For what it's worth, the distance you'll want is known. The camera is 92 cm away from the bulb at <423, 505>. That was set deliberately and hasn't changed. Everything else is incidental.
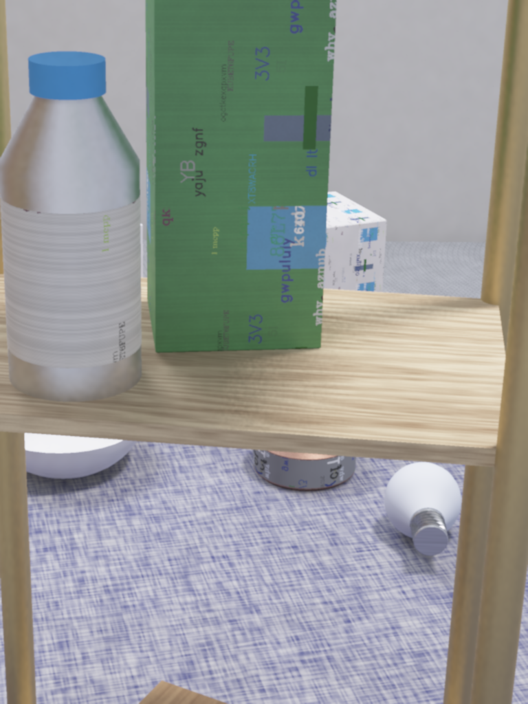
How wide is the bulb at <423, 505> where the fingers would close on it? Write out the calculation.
Distance ~ 92.0 cm, as given
Edge pixels: (399, 530), (453, 478)
Size in pixels = sqrt((453 - 399)**2 + (530 - 478)**2) = 75 px
Focal length ~ 1390 px
Real size = distance * size in pixels / focal length = 92.0 * 75 / 1390 = 5.0 cm
